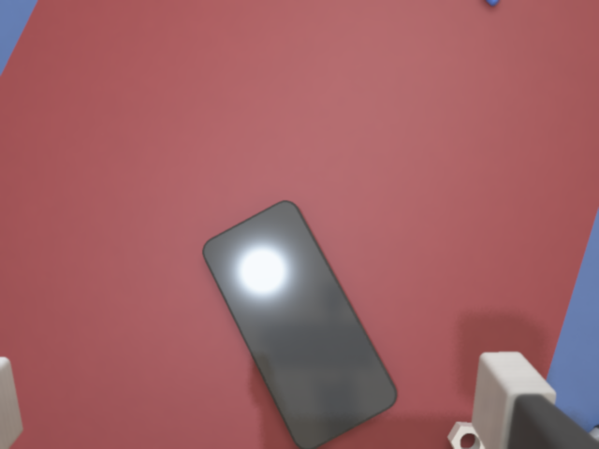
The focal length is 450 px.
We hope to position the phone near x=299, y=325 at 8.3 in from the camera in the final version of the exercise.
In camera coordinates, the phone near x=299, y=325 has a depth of 11.6 in.
